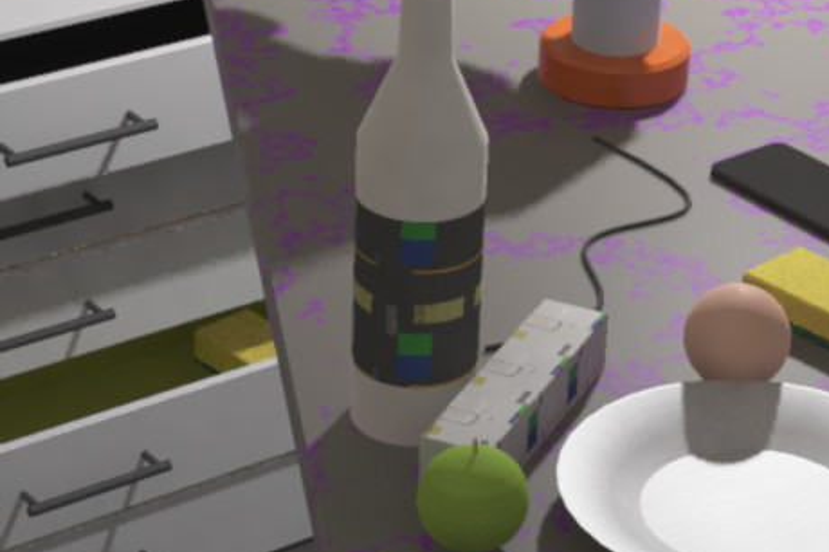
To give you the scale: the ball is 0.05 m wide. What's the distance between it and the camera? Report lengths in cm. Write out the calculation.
Real span ≈ 5.0 cm, as given
Edges: (685, 331), (790, 331)
Span in pixels = 790 − 685 = 105 px
Focal length ≈ 2890 px
Depth = focal length × real span ÷ span in pixels = 2890 × 5.0 ÷ 105 = 137.6 cm
